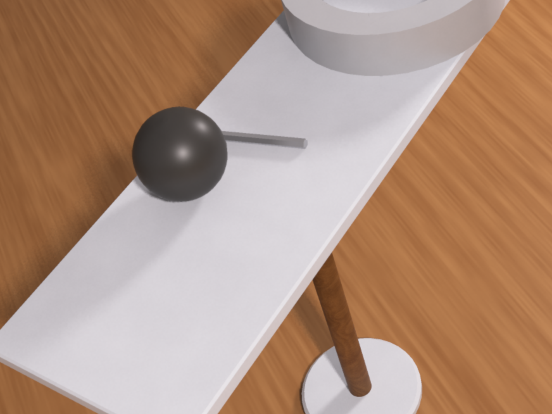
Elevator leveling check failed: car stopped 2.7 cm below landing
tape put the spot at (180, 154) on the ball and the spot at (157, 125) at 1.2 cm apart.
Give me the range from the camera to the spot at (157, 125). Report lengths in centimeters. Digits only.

30.5

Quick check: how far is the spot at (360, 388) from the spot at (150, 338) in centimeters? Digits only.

17.1

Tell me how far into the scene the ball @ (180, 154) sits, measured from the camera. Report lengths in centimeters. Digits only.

30.1

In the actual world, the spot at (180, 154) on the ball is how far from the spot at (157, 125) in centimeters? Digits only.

1.2

